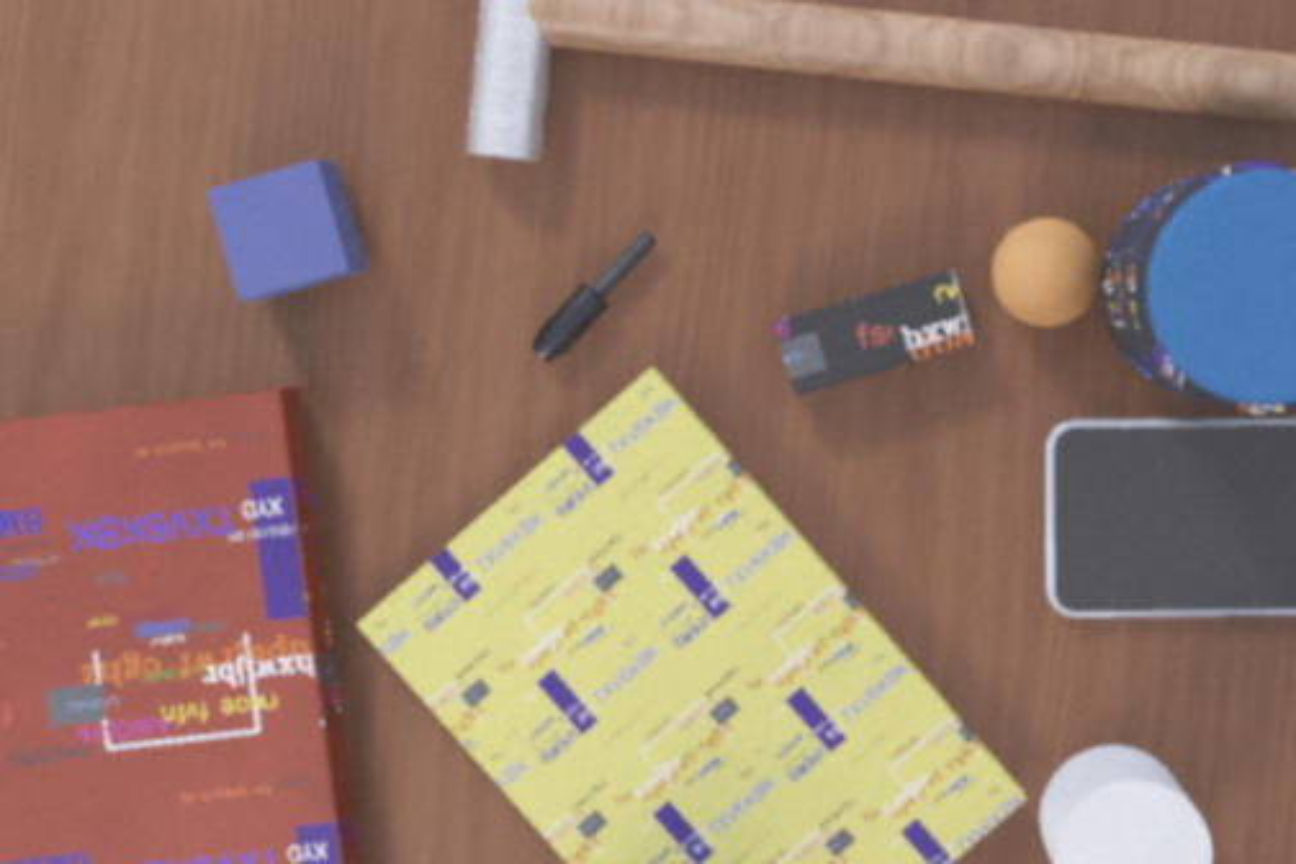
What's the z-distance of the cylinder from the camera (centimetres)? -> 93.3 cm
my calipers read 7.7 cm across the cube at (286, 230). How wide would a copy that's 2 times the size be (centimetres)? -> 15.4 cm
